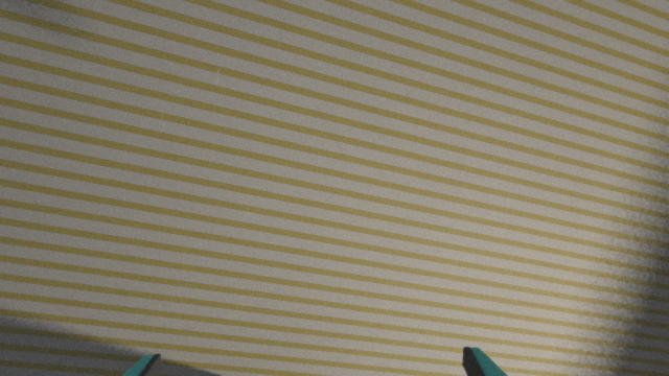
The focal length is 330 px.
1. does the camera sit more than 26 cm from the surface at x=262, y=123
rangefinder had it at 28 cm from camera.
Yes.
